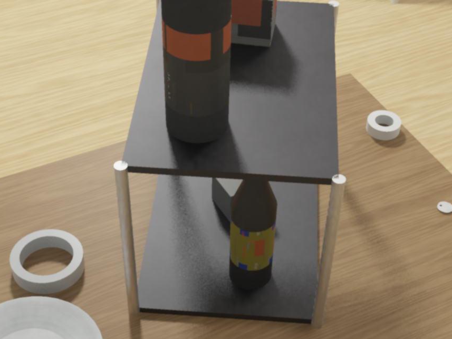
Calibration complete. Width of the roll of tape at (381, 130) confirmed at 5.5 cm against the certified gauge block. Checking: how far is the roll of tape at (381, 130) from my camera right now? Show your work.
True size ≈ 5.5 cm (as stated)
Edge pixels: (367, 122), (400, 128)
Apparent size = √((400 - 367)² + (128 - 122)²) = 34 px
Focal length ≈ 860 px
Distance = focal length × true size / apparent size = 860 × 5.5 / 34 = 139.1 cm
